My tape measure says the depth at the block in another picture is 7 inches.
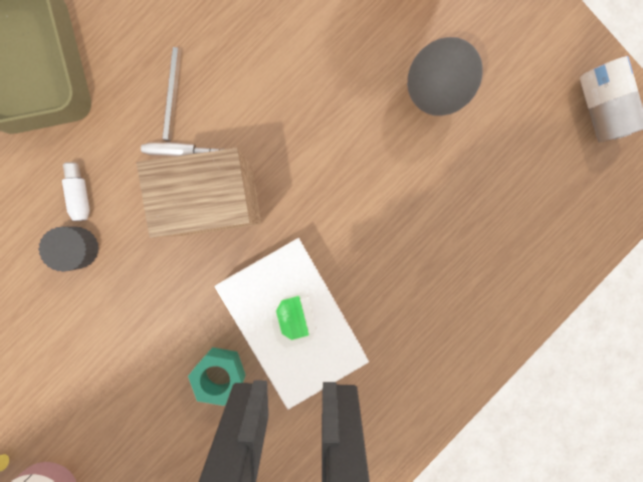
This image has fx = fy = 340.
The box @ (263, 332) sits 10 inches from the camera.
